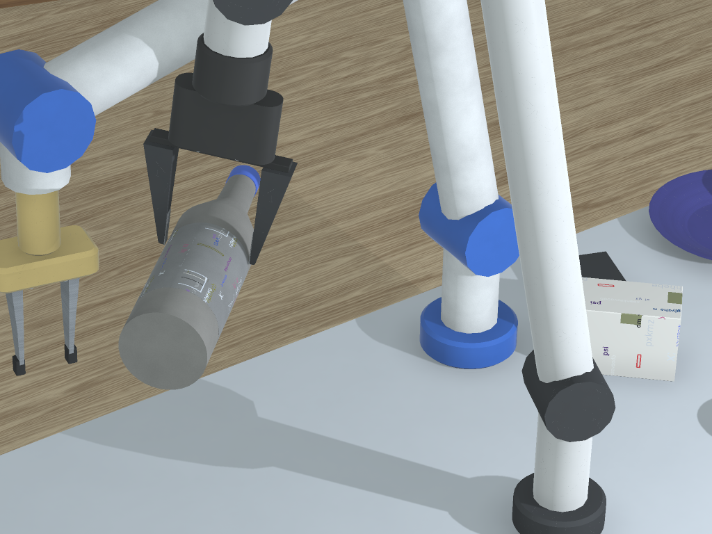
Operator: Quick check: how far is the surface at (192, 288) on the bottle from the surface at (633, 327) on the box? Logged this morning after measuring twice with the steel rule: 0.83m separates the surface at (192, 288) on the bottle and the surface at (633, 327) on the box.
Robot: 0.83m
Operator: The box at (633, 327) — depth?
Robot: The camera is 2.86m from the box at (633, 327).
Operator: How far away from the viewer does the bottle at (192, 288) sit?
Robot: That's 2.22m.
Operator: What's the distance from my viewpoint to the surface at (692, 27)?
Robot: 5.58m from the camera.
